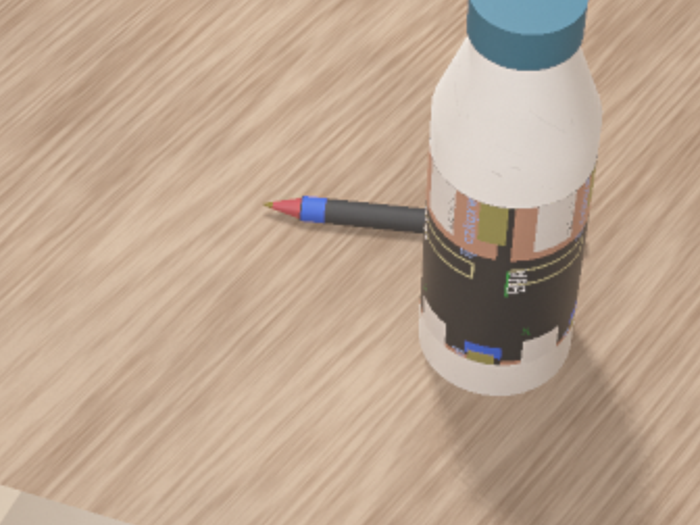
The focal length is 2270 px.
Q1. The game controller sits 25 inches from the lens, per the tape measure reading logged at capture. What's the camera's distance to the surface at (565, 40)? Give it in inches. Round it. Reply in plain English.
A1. Maybe 22 inches.

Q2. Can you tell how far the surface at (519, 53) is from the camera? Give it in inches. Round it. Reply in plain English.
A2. About 22 inches from the camera.

